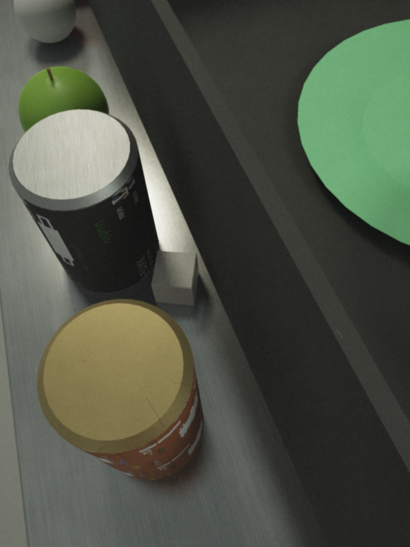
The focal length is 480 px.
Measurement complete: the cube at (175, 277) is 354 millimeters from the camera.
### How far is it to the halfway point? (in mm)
177 millimeters.

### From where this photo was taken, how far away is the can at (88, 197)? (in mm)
About 280 millimeters.

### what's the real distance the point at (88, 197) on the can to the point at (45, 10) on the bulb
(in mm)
About 314 millimeters.

